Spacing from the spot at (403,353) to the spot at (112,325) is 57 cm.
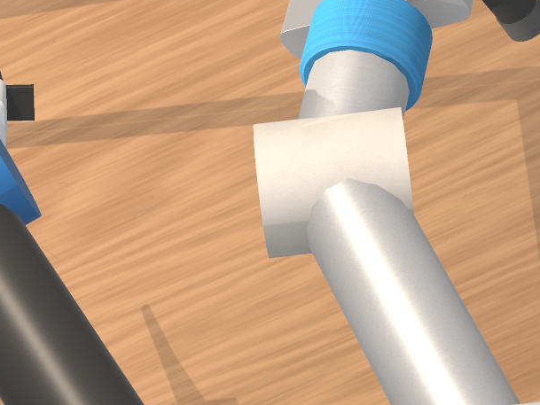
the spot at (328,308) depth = 160.7 cm
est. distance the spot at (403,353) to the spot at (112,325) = 57 cm
